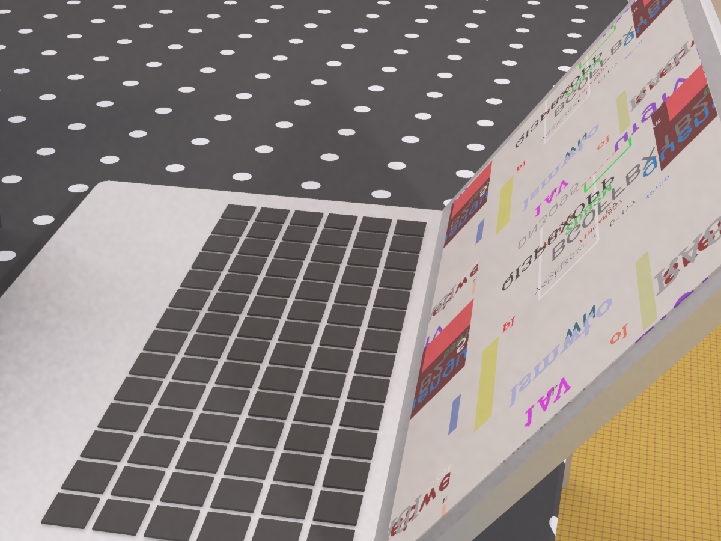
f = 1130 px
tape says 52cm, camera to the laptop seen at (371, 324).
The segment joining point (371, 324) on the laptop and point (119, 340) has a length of 11.4cm.
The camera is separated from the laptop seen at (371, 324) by 52cm.
